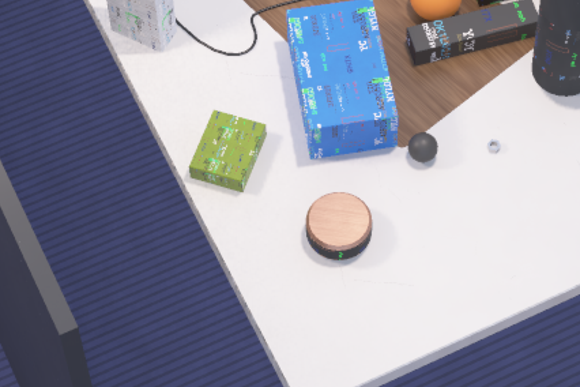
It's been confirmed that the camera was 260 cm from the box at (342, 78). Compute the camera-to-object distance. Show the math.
Distance from the camera = 260.0 cm (from the question)
So the depth is 260.0 cm.
